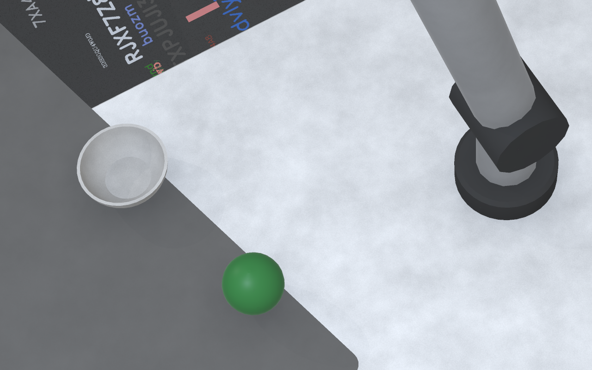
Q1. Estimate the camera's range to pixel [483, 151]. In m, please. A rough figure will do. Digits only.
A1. 1.4

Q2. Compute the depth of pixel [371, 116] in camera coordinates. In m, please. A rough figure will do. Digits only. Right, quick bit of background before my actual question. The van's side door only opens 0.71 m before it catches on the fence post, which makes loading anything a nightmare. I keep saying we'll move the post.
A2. 1.5

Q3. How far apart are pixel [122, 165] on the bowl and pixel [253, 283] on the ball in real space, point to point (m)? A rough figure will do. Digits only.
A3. 0.2

